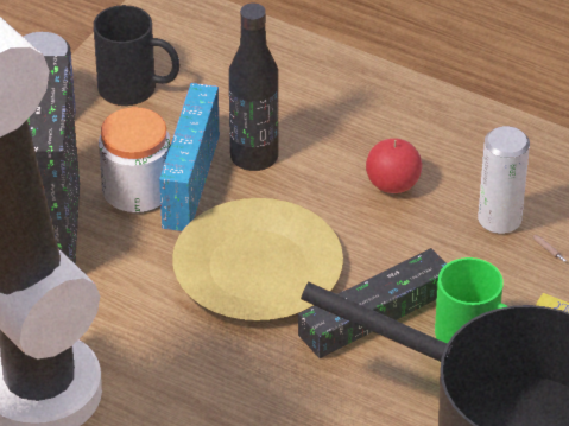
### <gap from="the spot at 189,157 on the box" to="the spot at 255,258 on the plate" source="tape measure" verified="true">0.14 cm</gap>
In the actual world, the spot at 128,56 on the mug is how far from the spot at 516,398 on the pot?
0.67 metres

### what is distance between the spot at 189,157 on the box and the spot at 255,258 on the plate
I think there's been a mix-up: it looks like 0.14 metres, not 0.14 cm.

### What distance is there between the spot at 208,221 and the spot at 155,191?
0.07 metres

